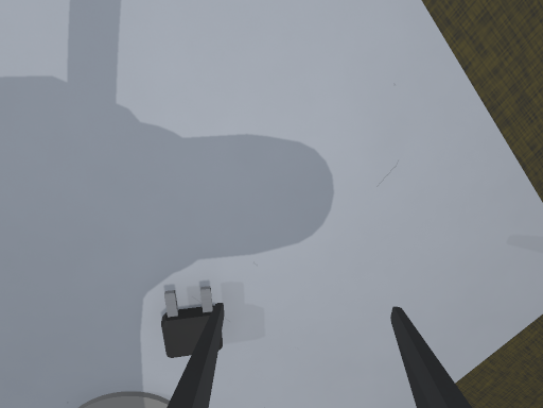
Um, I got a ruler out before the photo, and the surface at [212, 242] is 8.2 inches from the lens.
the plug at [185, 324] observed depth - 8.2 inches
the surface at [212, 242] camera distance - 8.2 inches
